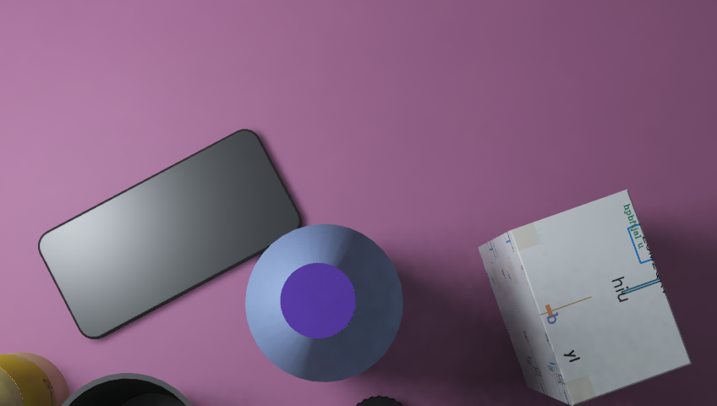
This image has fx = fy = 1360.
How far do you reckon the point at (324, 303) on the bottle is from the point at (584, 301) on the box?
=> Approximately 17.7 cm
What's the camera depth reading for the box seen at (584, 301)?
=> Approximately 66.5 cm
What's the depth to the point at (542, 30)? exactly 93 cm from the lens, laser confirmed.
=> 93 cm
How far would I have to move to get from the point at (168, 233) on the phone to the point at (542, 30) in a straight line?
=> Approximately 28.9 cm
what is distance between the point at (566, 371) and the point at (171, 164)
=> Approximately 33.1 cm
